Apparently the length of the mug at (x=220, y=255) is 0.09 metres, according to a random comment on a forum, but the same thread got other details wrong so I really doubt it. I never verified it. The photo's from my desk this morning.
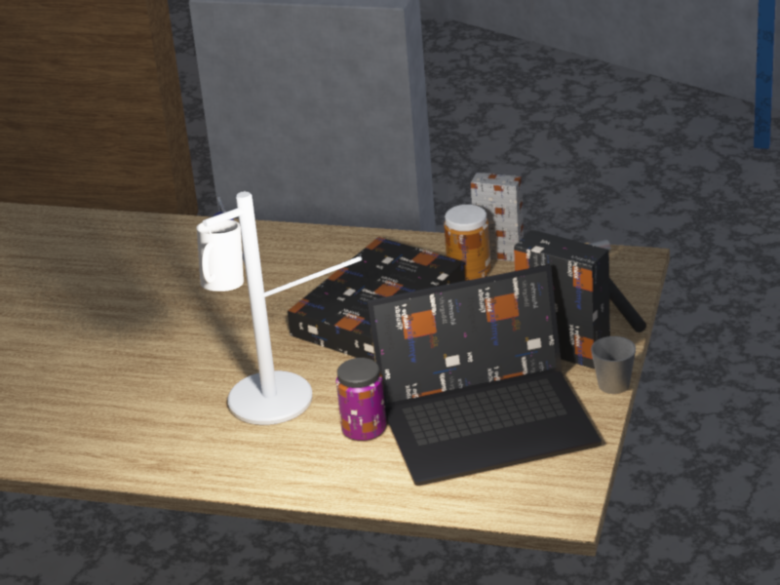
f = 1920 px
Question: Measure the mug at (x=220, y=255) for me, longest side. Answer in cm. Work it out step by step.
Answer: Depth ≈ 317.8 cm
Edge pixels: (218, 223), (222, 290)
Span in the image = sqrt((222 - 218)^2 + (290 - 223)^2) = 67 px
Physical span = depth * span in the image / focal length = 317.8 * 67 / 1920 = 11.1 cm
